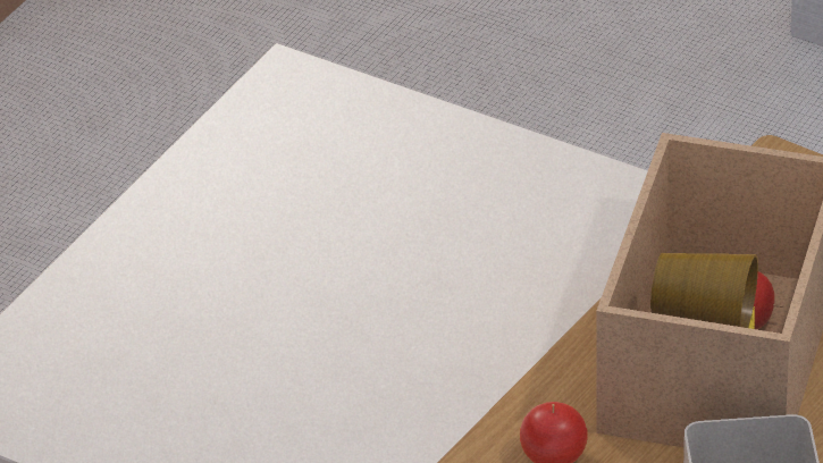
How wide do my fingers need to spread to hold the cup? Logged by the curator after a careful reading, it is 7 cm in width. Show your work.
True size ≈ 7.0 cm (your figure)
So the width is 7.0 cm.
